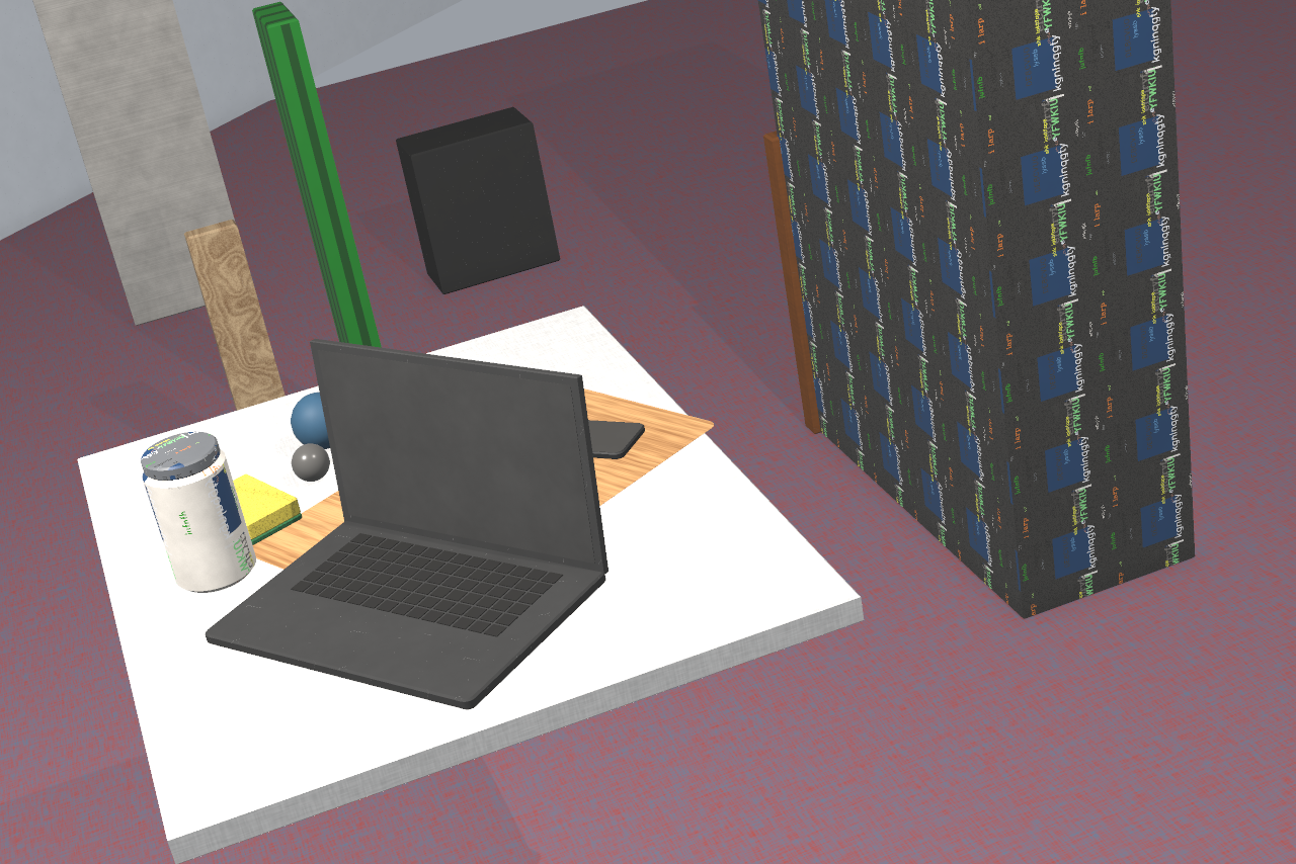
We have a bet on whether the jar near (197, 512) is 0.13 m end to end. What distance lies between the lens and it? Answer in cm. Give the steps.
Actual size ≈ 16.5 cm
Opposite edges: (173, 435), (222, 588)
Apparent size = √((222 - 173)² + (588 - 435)²) = 161 px
Focal length ≈ 1970 px
Distance = focal length × actual size / apparent size = 1970 × 16.5 / 161 = 201.9 cm
